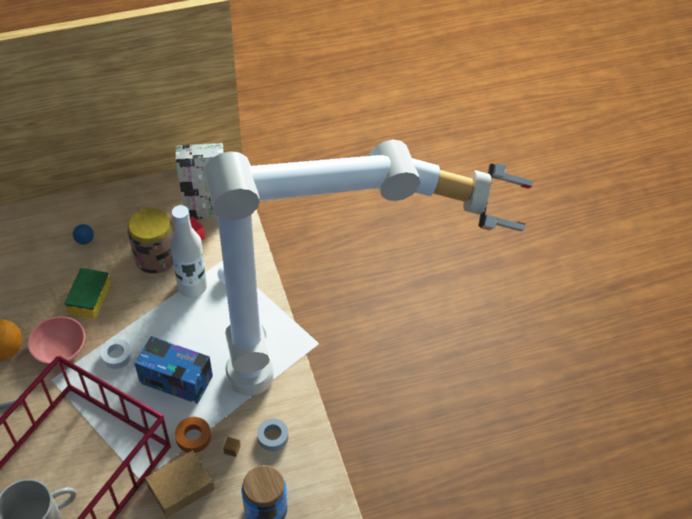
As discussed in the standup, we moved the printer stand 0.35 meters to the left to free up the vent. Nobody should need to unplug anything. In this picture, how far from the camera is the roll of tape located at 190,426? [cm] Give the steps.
Physical span ≈ 6.4 cm
Endpoints: (175, 435), (210, 435)
Span in the image = 210 − 175 = 35 px
Focal length ≈ 990 px
Distance = focal length × physical span ÷ span in the image = 990 × 6.4 ÷ 35 = 181.0 cm
